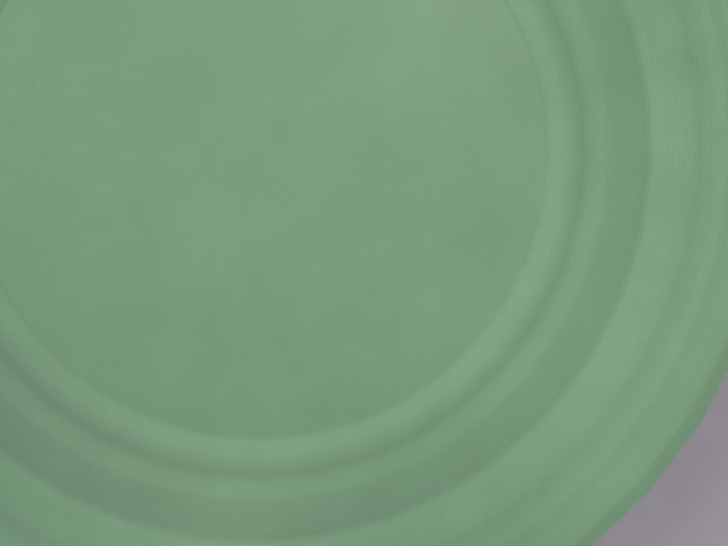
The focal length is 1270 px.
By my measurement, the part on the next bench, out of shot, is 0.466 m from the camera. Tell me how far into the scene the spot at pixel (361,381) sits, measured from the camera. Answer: 0.268 m
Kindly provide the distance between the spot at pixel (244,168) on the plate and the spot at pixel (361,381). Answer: 0.051 m
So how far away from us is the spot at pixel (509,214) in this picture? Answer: 0.265 m
